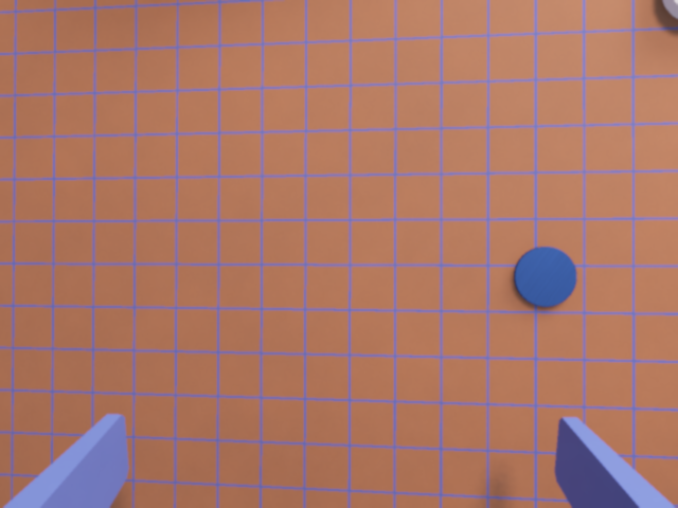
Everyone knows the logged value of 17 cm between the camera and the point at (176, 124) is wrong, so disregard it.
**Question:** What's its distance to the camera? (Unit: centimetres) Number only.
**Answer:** 18.5

